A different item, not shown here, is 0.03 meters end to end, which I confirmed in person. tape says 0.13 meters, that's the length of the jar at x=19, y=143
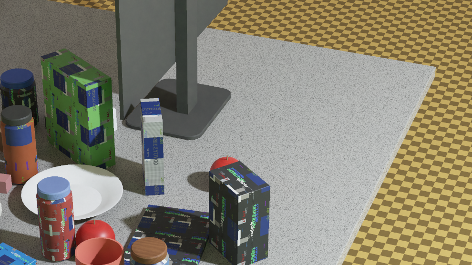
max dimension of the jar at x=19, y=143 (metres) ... 0.13
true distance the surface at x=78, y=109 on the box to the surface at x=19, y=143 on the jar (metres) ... 0.11
